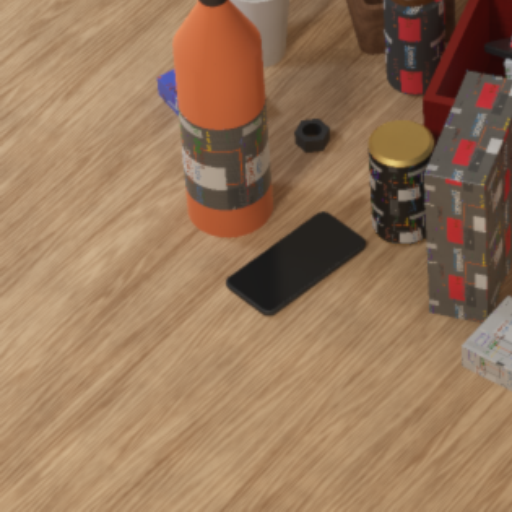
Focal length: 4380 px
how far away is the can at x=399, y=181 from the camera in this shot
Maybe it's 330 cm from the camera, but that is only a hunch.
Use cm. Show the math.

Physical span ~ 5.3 cm
Opposite edges: (371, 182), (423, 182)
Span in the image = 423 - 371 = 52 px
Depth = focal length * physical span / span in the image = 4380 * 5.3 / 52 = 446.4 cm
